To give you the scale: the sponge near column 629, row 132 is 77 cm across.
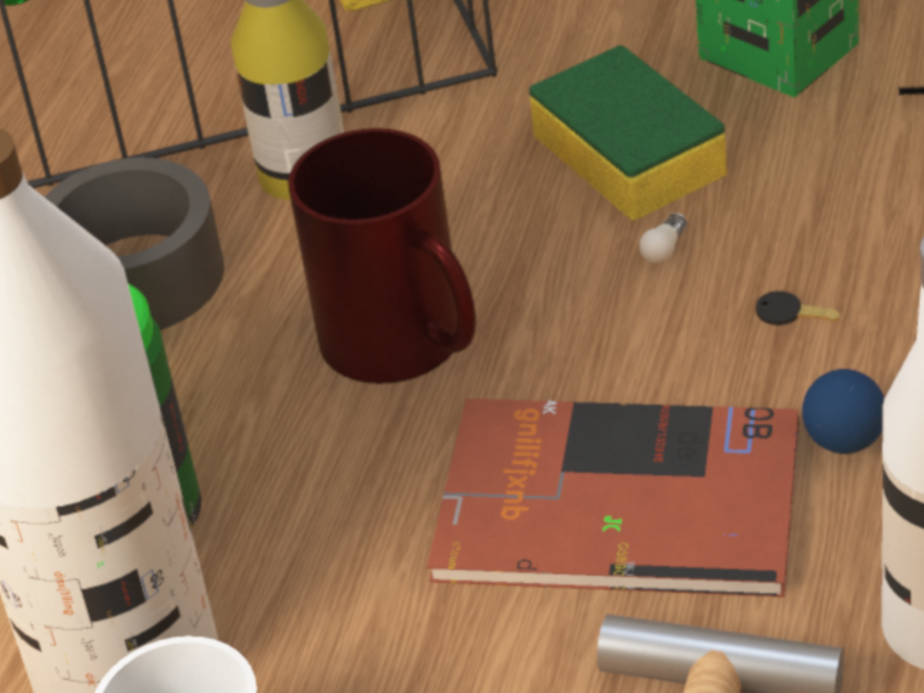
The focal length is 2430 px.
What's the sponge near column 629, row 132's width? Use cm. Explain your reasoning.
77 cm can't be right, so I'll go by the picture.
Depth ~ 140.6 cm
Edges: (586, 179), (669, 81)
Span in pixels = sqrt((669 - 586)**2 + (179 - 81)**2) = 128 px
Physical span = depth * span in pixels / focal length = 140.6 * 128 / 2430 = 7.4 cm
